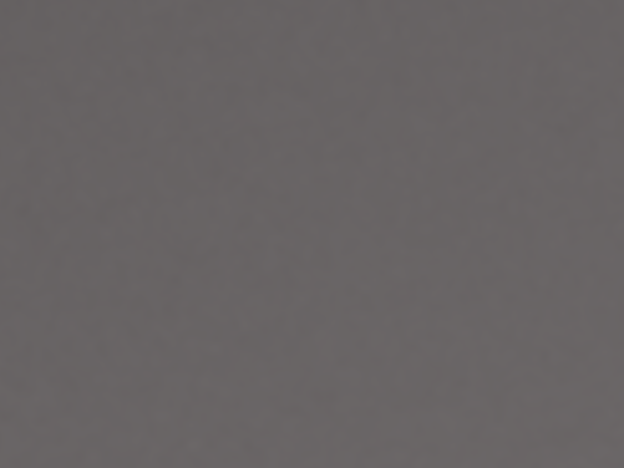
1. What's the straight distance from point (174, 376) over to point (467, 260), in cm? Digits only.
3.9
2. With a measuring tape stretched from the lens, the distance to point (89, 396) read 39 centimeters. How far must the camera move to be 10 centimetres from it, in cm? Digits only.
29
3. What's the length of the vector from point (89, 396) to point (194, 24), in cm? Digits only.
5.1
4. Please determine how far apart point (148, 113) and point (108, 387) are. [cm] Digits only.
3.7
